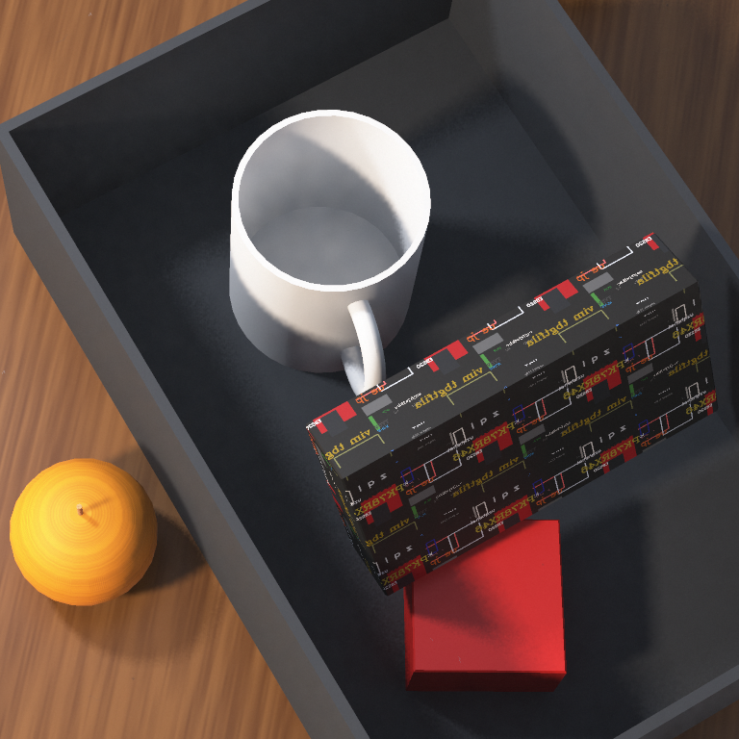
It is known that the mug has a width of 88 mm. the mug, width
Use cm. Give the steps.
Physical size = 8.8 cm (from the question)
No estimate is needed, so the answer is 8.8 cm.
